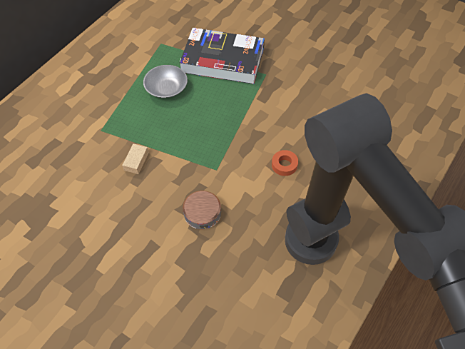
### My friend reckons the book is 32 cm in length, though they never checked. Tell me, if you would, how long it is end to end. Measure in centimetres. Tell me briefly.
around 21 cm

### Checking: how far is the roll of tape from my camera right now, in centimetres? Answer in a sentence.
I'd say 112.6 cm.

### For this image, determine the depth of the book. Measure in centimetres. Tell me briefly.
Estimated at 128.4 cm.

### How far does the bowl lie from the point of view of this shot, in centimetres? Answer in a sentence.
It's 128.3 cm away.

